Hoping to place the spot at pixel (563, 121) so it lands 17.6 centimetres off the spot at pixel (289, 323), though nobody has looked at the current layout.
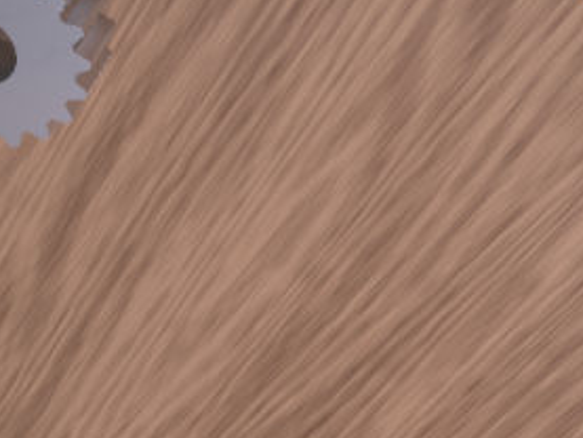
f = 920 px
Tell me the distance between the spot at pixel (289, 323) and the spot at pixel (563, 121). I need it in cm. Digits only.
8.4
